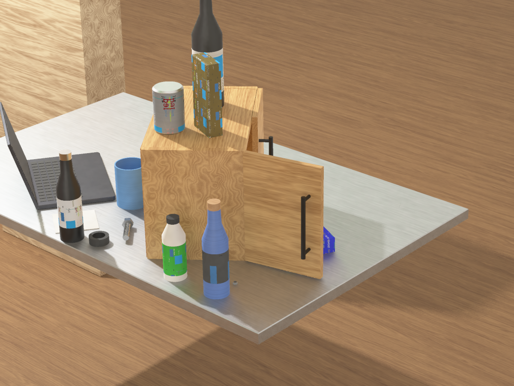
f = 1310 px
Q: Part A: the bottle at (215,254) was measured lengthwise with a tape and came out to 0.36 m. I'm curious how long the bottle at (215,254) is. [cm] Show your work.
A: Real span = 36.0 cm (from the question)
So the length is 36.0 cm.
